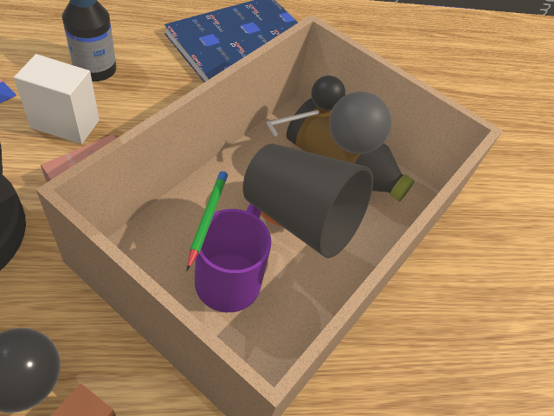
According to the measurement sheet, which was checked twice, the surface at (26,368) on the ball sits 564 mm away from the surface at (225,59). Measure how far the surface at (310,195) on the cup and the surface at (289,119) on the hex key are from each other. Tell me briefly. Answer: 229 mm
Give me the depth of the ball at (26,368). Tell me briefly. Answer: That's 485 mm.
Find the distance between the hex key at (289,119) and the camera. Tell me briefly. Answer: 719 mm from the camera.
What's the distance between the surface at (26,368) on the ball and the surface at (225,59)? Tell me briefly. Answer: 564 mm, going by the figure you gave.
